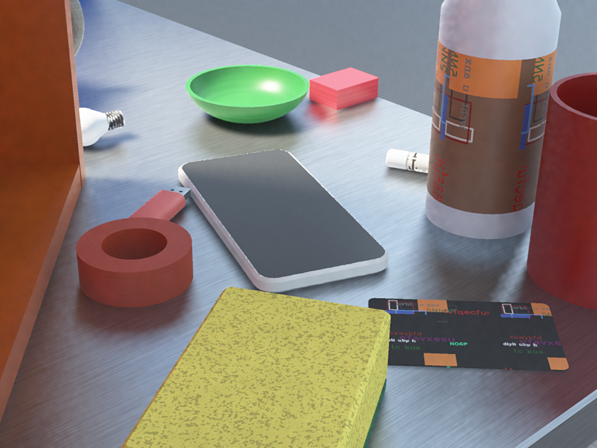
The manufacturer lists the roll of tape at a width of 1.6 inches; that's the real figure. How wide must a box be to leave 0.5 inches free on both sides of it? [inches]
2.6 inches

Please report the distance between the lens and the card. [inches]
13.6 inches

